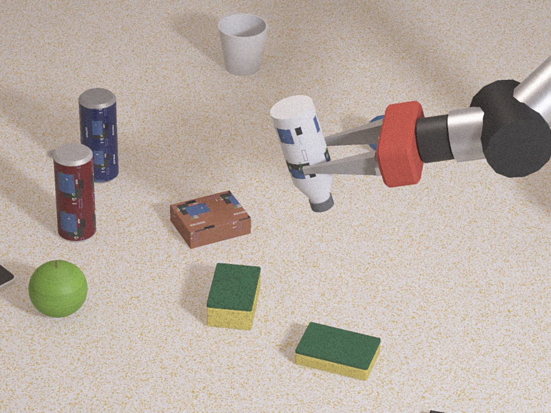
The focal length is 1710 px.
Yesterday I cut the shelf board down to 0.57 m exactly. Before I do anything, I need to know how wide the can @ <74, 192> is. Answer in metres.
0.05 m.
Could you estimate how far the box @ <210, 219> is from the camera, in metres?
2.36 m.
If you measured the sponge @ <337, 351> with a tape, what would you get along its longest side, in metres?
0.1 m.
